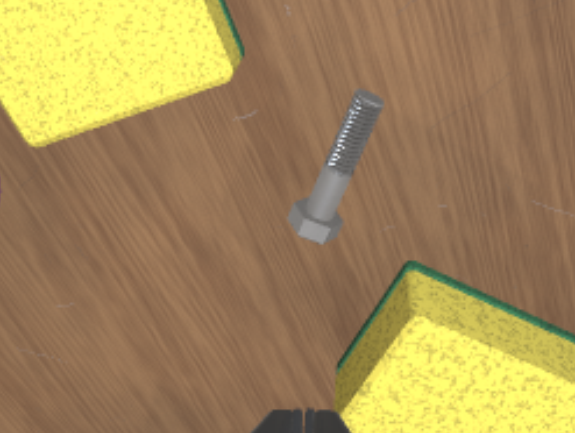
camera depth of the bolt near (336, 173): 7.9 inches
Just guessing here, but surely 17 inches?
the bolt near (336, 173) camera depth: 7.9 inches
